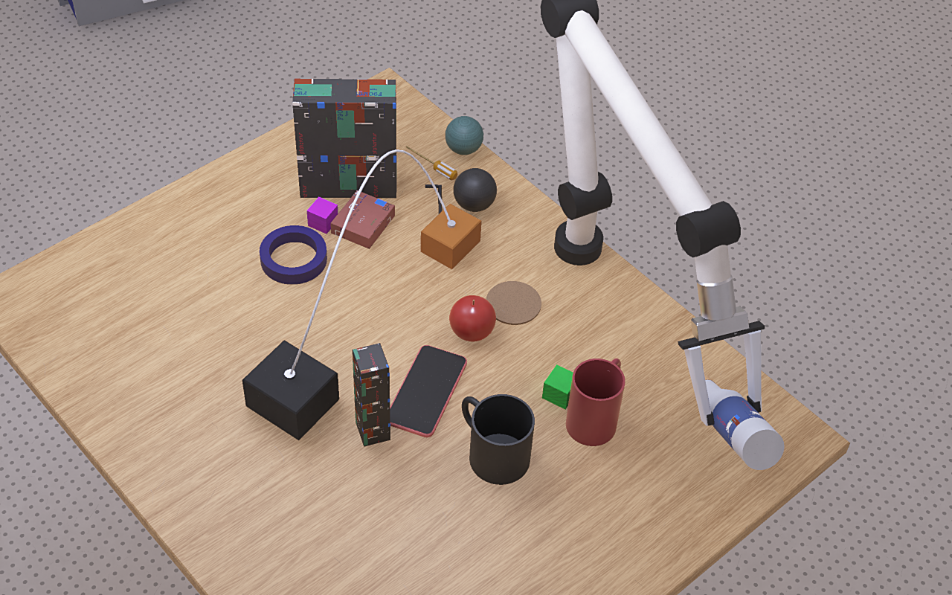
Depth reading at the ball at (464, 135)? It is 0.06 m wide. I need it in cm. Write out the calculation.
Physical size = 6.0 cm (as stated)
Edge pixels: (445, 135), (483, 135)
Size in pixels = 483 - 445 = 38 px
Focal length ~ 1420 px
Depth = focal length * physical size / size in pixels = 1420 * 6.0 / 38 = 224.2 cm
